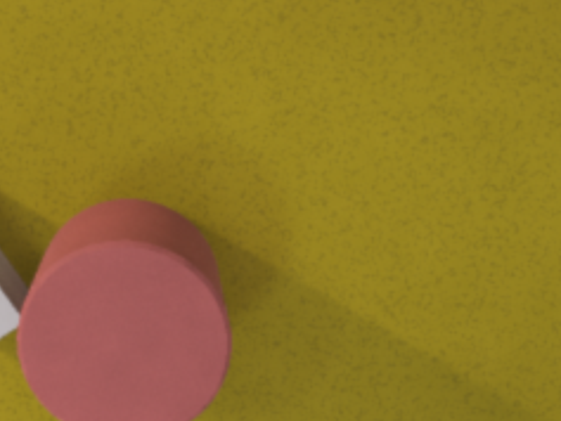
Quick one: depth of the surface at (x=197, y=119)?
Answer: 251 mm
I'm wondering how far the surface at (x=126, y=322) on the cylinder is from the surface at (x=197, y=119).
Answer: 68 mm
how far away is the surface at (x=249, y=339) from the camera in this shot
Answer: 271 mm
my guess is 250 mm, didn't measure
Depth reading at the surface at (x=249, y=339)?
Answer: 271 mm
